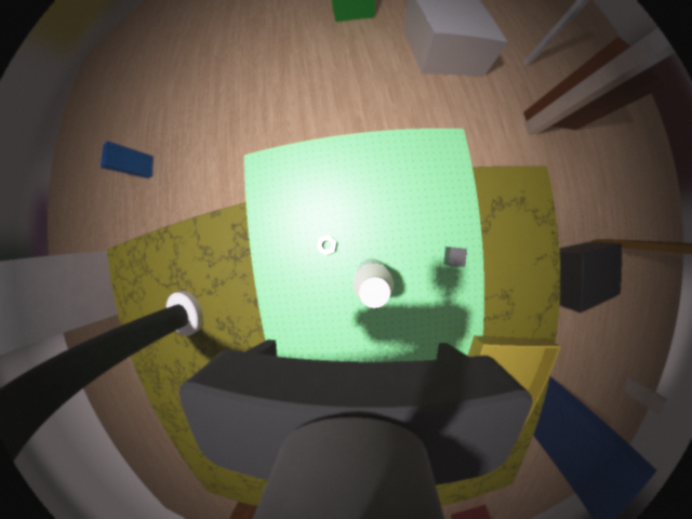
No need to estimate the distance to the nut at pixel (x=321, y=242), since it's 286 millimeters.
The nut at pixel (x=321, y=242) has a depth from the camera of 286 millimeters.
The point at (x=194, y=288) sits 320 millimeters from the camera.
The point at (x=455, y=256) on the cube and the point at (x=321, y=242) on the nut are 159 millimeters apart.
